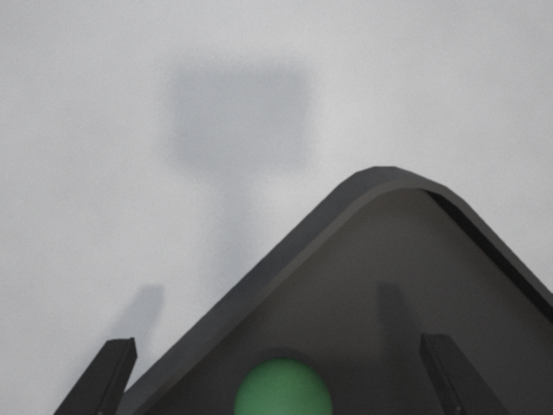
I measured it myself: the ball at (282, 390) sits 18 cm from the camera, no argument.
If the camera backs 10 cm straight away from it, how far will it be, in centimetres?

28 cm

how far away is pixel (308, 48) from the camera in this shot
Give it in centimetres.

18.9 cm

